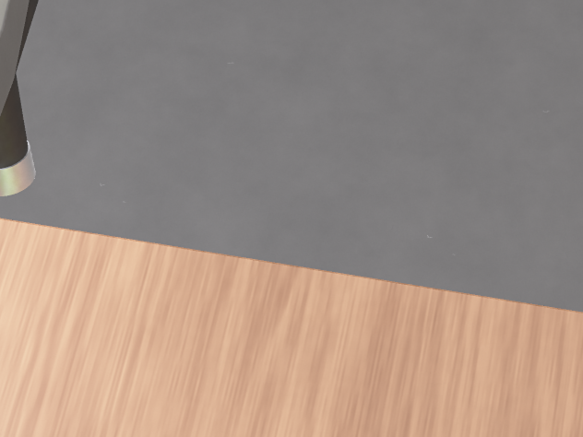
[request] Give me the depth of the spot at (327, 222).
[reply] 1.836 metres
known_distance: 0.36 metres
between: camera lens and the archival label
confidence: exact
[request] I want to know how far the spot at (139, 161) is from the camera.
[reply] 1.874 metres
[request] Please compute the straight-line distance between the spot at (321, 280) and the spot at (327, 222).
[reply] 0.757 metres
